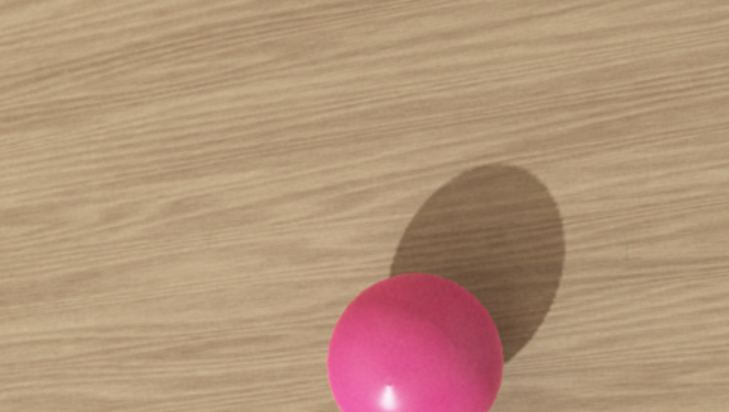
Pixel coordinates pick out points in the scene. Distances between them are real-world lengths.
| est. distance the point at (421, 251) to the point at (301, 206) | 5.9 cm |
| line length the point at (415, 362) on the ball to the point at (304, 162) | 12.2 cm |
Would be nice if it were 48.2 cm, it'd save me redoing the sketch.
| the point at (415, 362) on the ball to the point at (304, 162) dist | 12.2 cm |
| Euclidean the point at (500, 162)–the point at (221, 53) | 13.9 cm |
